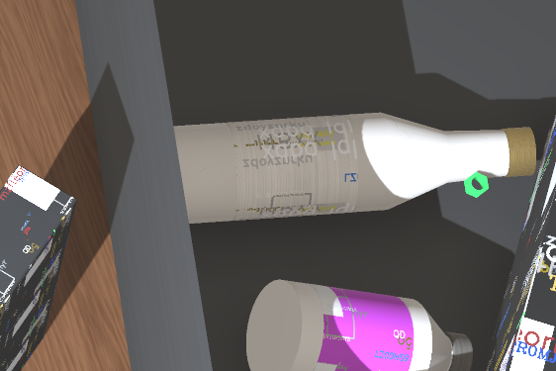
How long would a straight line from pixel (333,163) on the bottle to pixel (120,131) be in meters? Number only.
0.14
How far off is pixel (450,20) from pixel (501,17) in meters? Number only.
0.03
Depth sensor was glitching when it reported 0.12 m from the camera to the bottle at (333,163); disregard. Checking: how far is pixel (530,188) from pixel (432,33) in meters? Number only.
0.12
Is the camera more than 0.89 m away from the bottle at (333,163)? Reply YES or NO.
YES
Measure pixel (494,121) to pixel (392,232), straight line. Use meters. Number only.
0.11
